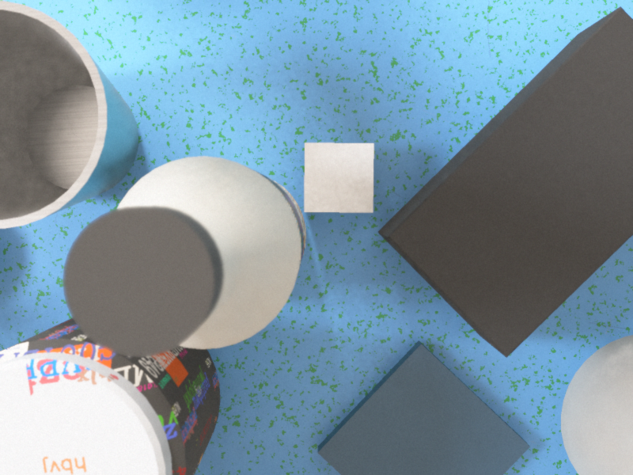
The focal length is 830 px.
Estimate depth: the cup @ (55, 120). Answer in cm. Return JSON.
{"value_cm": 38.9}
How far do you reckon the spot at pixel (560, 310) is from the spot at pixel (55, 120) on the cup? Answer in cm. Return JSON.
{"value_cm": 25.5}
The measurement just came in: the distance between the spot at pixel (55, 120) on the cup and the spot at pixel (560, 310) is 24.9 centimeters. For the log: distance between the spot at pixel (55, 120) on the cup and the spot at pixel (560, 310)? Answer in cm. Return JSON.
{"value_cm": 24.9}
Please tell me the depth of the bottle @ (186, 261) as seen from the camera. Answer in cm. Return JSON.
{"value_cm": 16}
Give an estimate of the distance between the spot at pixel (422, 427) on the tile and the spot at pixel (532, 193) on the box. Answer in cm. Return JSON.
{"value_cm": 12.1}
